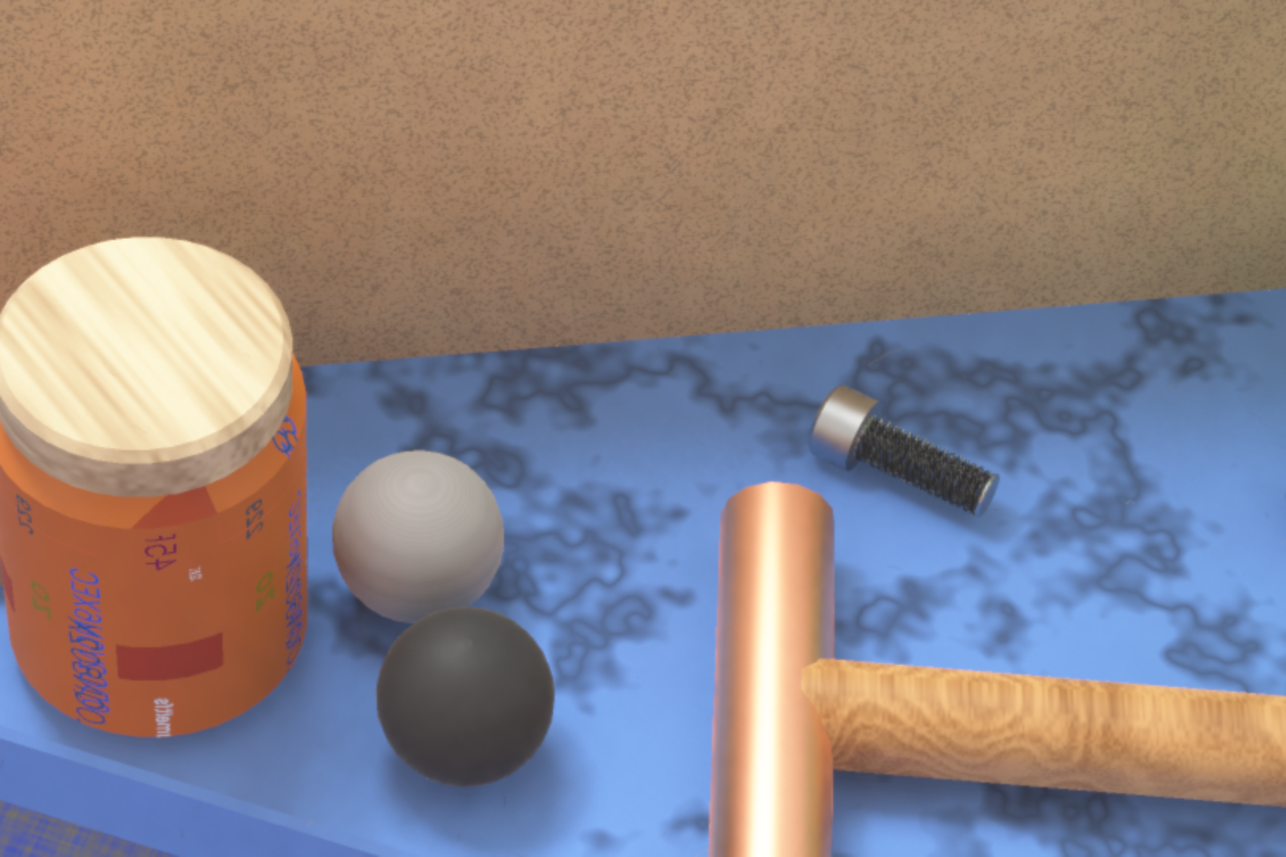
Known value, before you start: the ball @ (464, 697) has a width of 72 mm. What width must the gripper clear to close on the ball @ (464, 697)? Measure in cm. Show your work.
Physical size ≈ 7.2 cm (your figure)
So the width is 7.2 cm.
